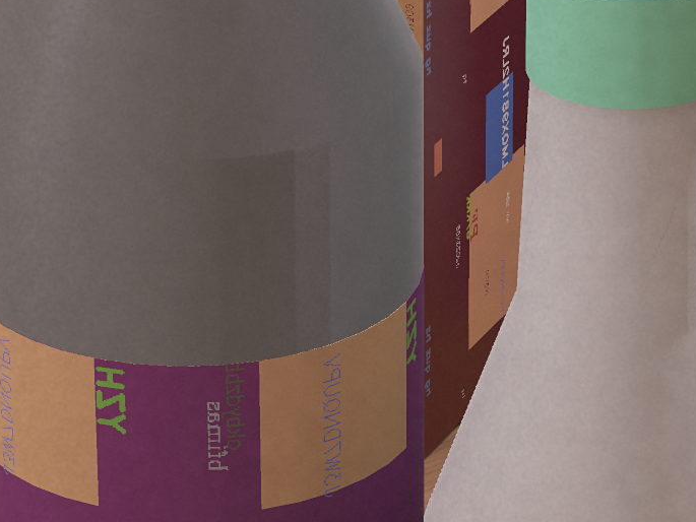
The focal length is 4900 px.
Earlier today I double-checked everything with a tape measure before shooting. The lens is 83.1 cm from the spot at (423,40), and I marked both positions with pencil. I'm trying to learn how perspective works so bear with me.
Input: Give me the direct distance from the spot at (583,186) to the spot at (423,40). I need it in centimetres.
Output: 25.3 cm
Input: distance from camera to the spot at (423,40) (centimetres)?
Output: 83.1 cm
